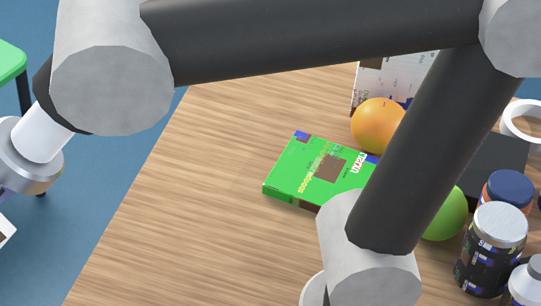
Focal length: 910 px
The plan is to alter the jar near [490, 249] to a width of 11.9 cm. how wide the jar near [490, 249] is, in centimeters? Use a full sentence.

The physical width of the jar near [490, 249] comes out to 6.8 cm.

